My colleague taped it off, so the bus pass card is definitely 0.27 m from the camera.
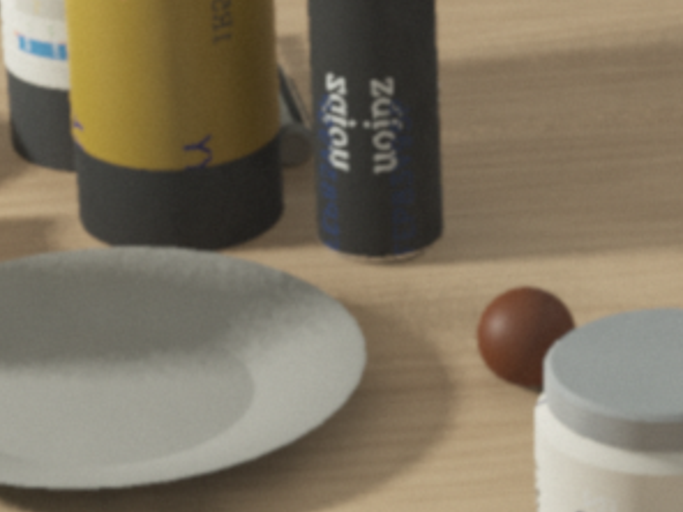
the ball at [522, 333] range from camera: 2.11 m
